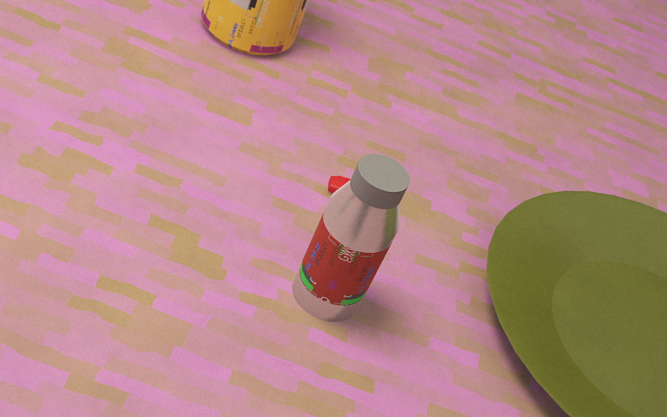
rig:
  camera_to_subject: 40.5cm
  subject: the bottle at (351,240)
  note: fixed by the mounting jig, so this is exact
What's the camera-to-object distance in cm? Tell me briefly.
40.5cm, as you mentioned.

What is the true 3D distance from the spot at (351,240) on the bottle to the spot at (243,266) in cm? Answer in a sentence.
I get 6.2cm.

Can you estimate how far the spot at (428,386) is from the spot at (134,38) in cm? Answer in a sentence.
It comes to 24.7cm.

